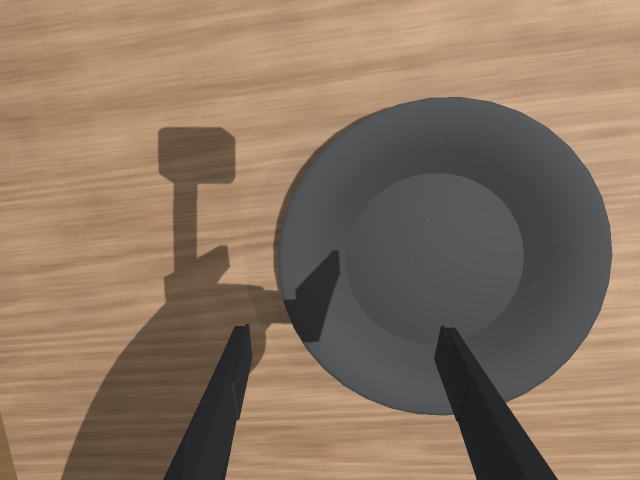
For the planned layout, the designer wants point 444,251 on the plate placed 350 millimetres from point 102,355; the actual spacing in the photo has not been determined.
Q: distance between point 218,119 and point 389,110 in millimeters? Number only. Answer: 119
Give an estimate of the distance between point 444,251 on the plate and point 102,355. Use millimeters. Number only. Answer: 278
